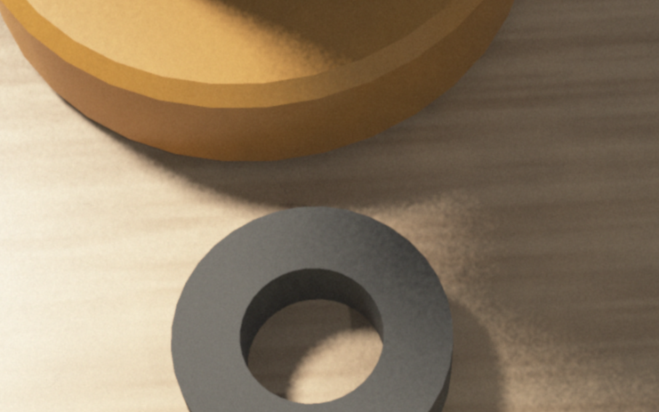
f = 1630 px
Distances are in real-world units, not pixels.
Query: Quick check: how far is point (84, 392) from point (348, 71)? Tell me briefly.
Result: Straight line: 96 millimetres.
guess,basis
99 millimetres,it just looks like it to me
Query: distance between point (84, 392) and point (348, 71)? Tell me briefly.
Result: 96 millimetres
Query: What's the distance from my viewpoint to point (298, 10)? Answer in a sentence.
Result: That's 378 millimetres.
